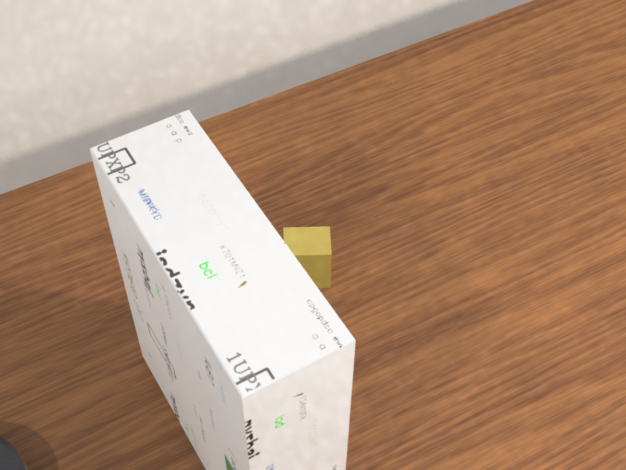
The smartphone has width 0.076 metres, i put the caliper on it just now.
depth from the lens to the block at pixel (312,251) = 0.645 metres.
